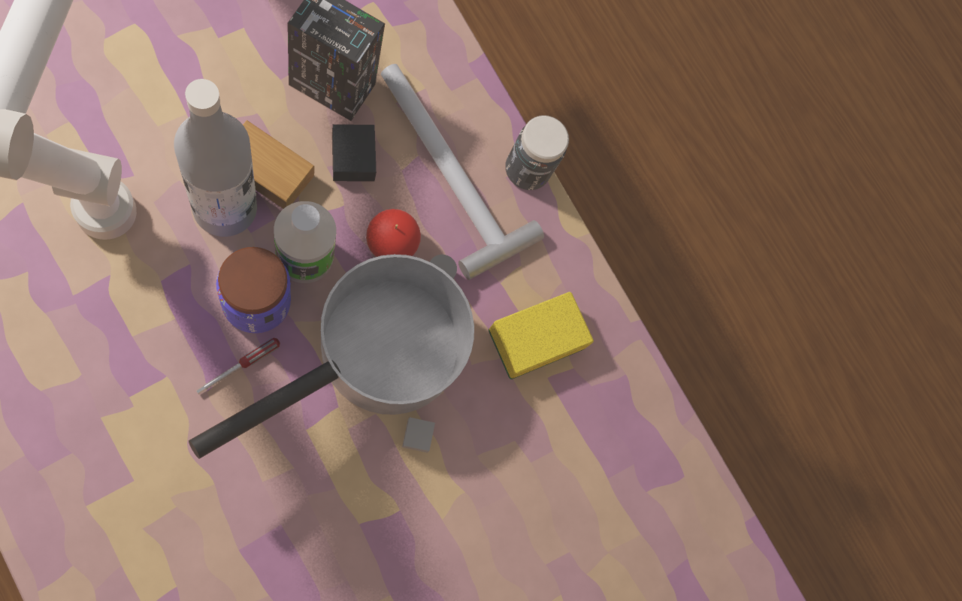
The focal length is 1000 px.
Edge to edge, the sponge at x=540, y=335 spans 71 mm.
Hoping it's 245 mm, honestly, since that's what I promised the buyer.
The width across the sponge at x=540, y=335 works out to 71 mm.
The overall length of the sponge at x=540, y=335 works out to 111 mm.
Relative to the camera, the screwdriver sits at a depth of 1150 mm.
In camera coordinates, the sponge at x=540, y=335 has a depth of 1191 mm.
